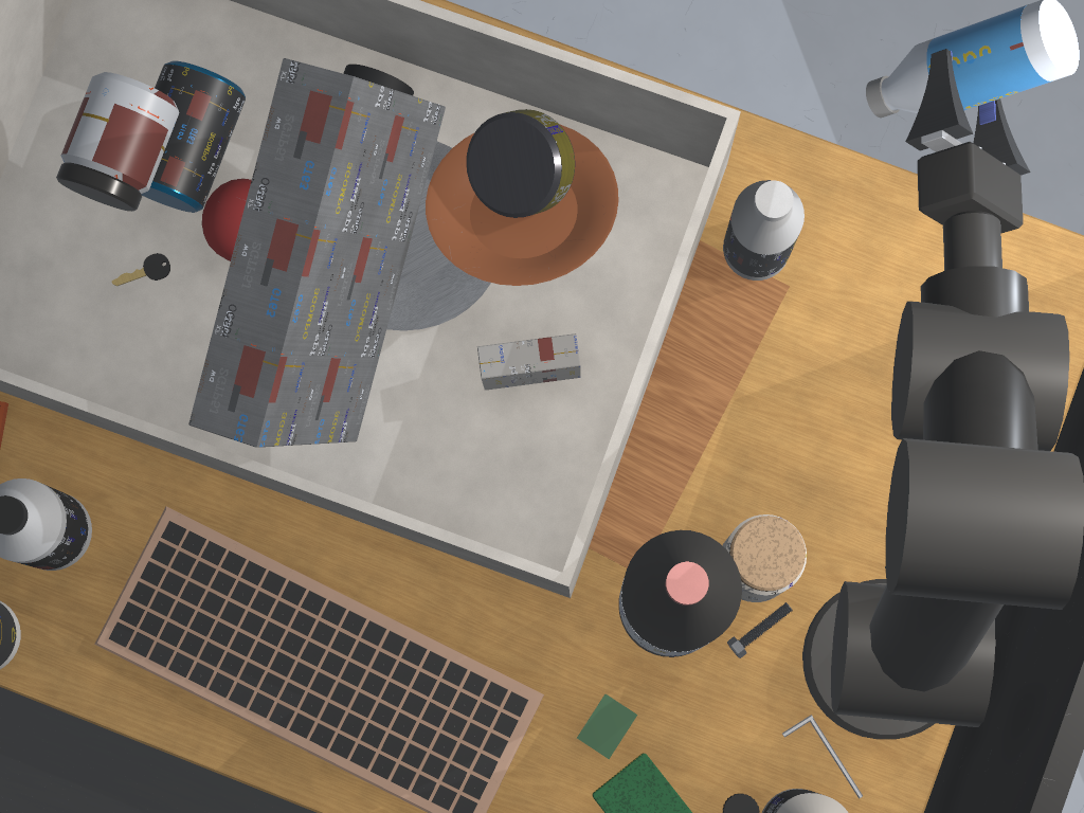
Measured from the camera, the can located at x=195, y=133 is 184 centimeters away.
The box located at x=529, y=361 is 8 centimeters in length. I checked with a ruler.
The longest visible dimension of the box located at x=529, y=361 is 8 centimeters.
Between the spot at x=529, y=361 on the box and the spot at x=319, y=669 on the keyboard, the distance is 30 centimeters.
